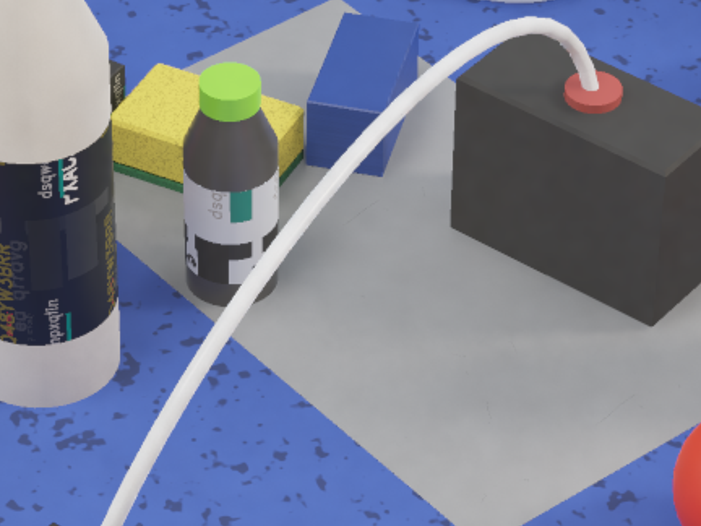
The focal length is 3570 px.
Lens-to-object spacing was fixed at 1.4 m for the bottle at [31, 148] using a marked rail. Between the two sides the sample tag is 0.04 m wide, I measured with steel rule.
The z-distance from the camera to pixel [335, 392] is 1.5 m.
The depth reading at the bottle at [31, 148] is 1.4 m.
